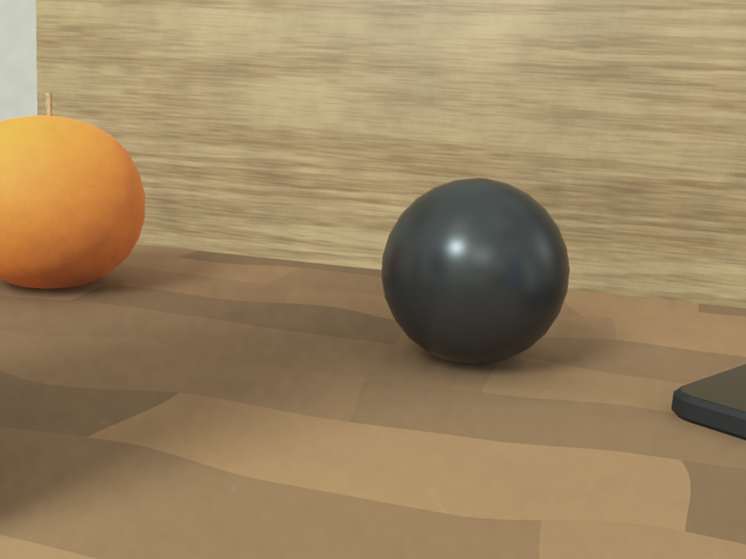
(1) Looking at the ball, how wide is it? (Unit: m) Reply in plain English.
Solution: Around 0.064 m across.
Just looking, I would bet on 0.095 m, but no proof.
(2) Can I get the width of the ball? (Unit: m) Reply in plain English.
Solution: That'd be about 0.064 m.
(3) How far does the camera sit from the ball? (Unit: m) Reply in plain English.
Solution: Its depth is about 0.27 m.
